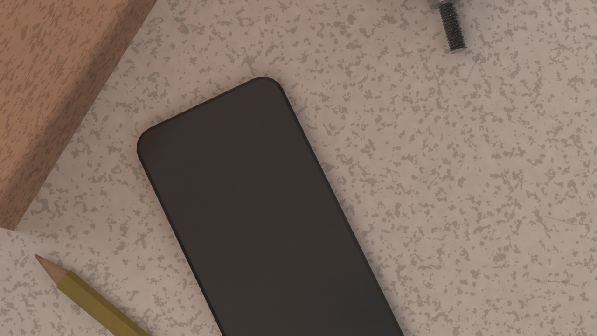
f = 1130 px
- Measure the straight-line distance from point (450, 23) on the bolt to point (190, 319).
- About 178 millimeters.
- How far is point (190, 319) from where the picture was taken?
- Roughly 509 millimeters.
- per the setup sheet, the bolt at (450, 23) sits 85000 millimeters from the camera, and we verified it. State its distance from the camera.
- That 85000 millimeters doesn't fit this picture. I'd estimate 515 millimeters.
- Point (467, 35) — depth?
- Approximately 526 millimeters.
